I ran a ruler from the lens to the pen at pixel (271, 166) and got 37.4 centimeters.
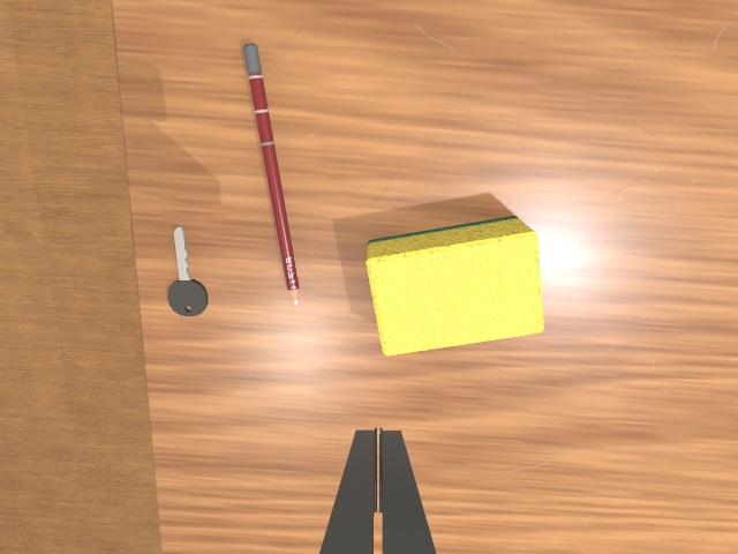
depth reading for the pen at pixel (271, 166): 37.4 centimeters
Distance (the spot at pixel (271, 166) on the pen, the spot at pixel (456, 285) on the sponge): 16 centimeters
